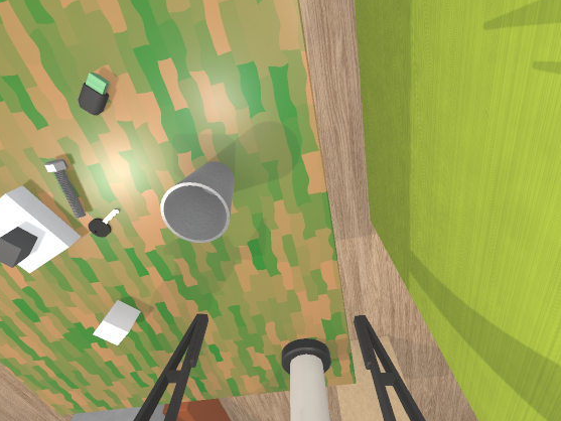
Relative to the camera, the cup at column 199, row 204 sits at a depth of 0.33 meters.
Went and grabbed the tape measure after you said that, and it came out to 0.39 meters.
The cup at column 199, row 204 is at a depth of 0.39 meters.
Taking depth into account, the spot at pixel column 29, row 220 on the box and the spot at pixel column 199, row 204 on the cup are 0.27 meters apart.
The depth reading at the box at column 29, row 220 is 0.42 meters.
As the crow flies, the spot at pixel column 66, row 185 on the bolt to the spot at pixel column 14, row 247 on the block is 0.12 meters.
